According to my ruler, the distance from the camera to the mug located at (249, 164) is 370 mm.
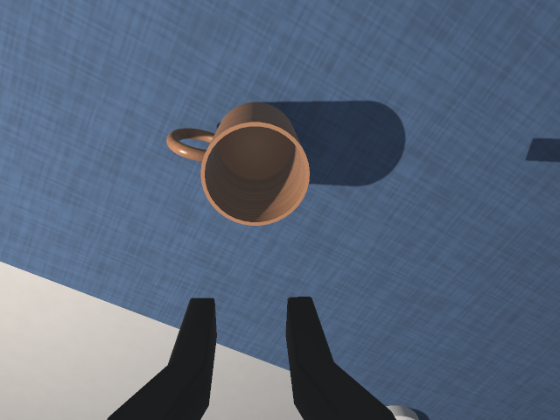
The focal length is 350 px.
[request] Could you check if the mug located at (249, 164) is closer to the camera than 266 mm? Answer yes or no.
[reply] no
